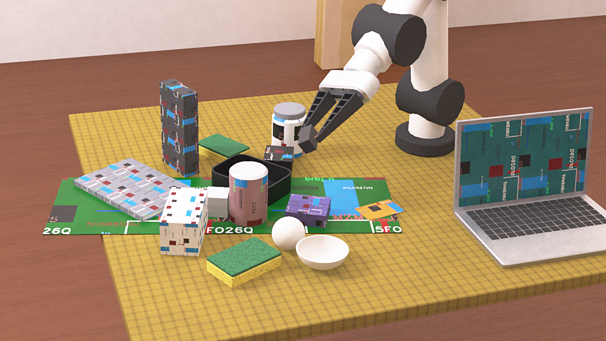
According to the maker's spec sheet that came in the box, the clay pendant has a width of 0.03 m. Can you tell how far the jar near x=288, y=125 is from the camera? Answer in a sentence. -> The z-distance from the camera to the jar near x=288, y=125 is 2 m.
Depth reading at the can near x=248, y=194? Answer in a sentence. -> The depth of the can near x=248, y=194 is 1.73 m.
